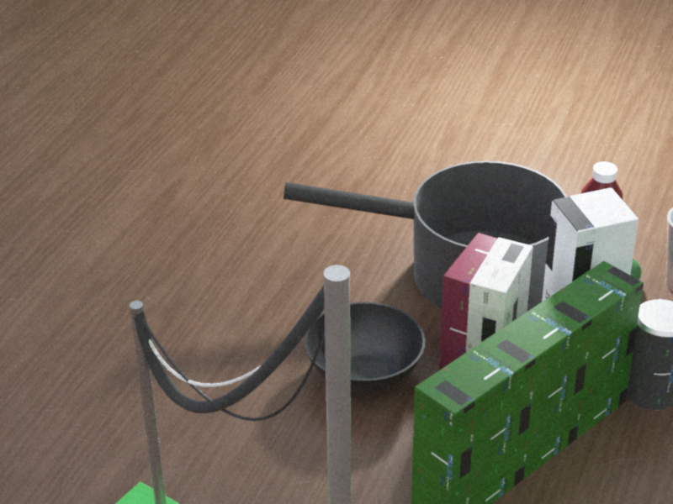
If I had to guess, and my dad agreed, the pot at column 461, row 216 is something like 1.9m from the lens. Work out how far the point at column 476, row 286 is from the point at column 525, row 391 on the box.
approx. 0.15m
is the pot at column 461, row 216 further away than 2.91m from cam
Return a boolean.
false
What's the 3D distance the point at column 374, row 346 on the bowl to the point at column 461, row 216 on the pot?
approx. 0.27m
